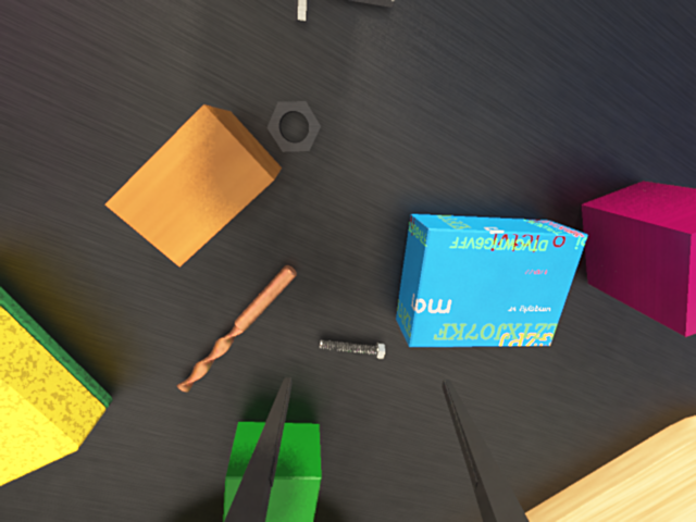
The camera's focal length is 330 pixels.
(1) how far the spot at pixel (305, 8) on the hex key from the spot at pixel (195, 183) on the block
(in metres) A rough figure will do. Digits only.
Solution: 0.08
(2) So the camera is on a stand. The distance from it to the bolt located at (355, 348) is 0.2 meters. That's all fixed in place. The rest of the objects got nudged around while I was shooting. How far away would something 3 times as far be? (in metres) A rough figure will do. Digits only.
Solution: 0.6
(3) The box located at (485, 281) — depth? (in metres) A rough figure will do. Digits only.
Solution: 0.17
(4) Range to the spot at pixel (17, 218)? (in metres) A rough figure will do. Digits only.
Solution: 0.16
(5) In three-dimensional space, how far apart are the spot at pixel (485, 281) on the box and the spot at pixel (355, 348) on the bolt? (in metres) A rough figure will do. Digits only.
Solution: 0.08
